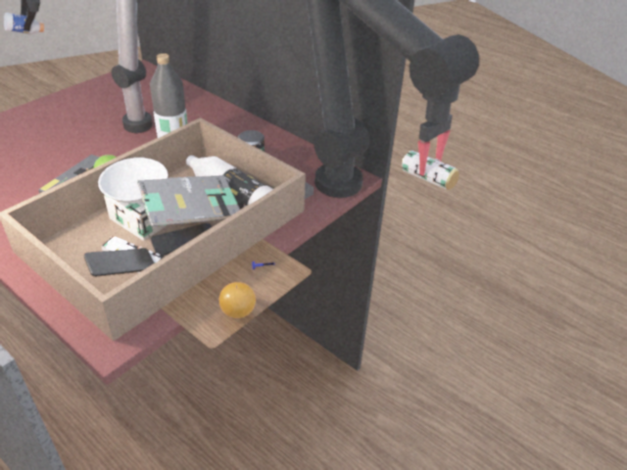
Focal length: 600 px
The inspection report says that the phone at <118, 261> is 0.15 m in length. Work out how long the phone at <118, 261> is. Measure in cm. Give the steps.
Physical size = 15.0 cm (as stated)
So the length is 15.0 cm.
